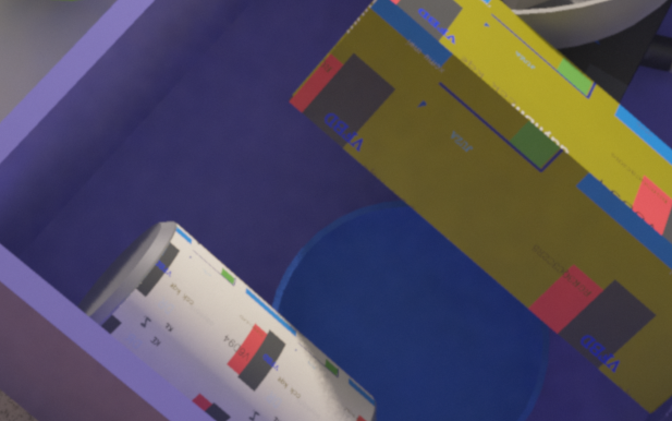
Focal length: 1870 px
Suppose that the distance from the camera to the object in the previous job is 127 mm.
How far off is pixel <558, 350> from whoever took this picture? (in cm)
Roughly 90.8 centimeters
